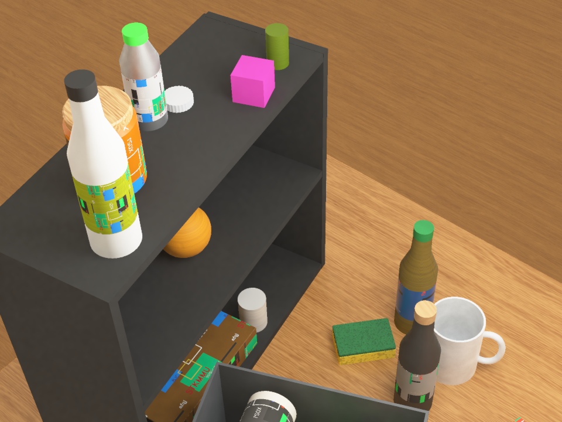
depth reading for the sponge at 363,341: 149 centimeters
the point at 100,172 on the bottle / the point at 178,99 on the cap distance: 29 centimeters
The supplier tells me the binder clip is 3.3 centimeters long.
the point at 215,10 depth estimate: 352 centimeters
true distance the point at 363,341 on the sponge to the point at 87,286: 60 centimeters
